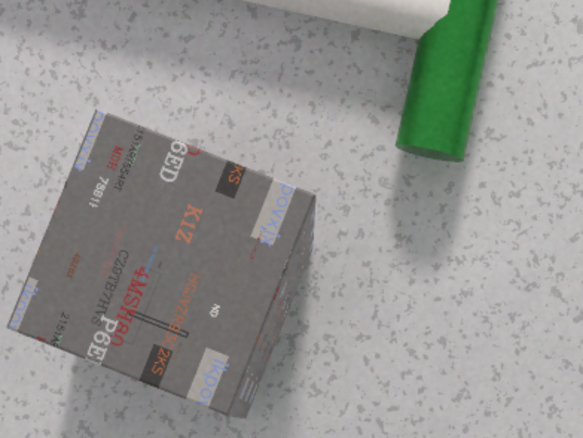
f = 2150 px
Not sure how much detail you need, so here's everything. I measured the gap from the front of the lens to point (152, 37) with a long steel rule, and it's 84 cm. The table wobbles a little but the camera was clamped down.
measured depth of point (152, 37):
84 cm
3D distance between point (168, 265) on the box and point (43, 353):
21 cm
